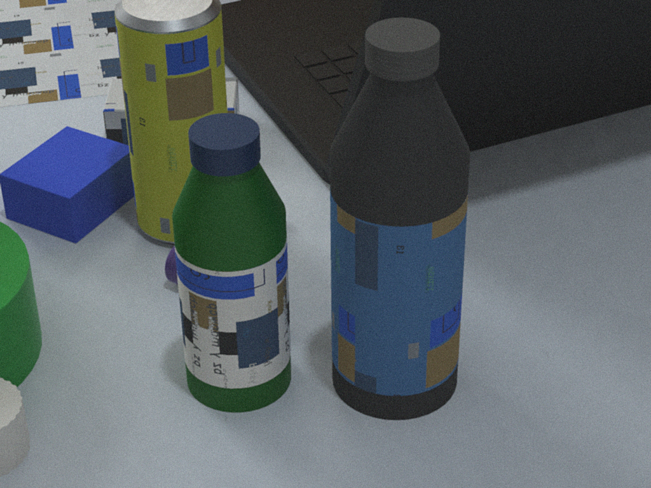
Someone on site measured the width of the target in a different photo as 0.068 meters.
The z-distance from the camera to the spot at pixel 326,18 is 0.951 meters.
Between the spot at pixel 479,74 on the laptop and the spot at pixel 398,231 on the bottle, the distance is 0.204 meters.
